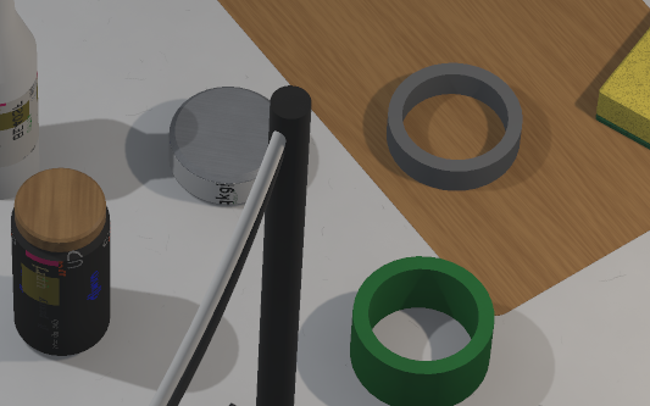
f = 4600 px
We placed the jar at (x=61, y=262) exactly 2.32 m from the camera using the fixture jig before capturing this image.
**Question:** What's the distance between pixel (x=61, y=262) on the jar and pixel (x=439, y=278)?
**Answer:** I get 0.21 m.

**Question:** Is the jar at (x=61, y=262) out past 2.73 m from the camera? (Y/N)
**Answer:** N.

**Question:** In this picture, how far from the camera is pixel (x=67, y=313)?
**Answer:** Depth: 2.36 m.

